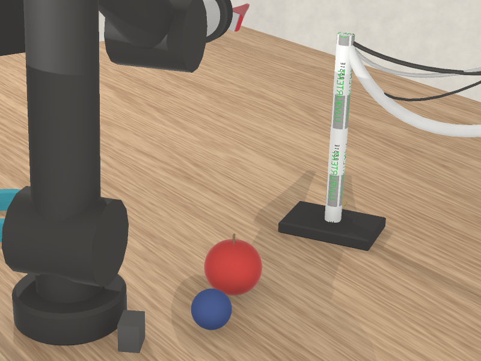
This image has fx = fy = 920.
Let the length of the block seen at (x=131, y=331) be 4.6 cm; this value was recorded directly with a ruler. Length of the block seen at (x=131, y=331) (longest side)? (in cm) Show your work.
Actual span ≈ 4.6 cm (as stated)
No estimate is needed, so the answer is 4.6 cm.
